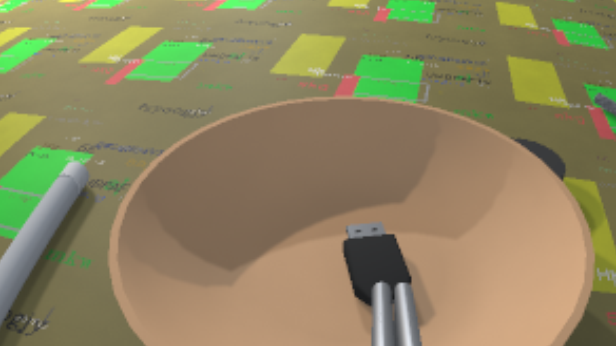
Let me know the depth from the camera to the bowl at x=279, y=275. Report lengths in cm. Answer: 18.8 cm.
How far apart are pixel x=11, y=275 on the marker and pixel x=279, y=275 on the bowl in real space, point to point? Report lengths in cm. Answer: 10.5 cm.
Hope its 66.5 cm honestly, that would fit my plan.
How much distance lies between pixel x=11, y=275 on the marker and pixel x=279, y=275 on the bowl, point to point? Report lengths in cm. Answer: 10.5 cm.
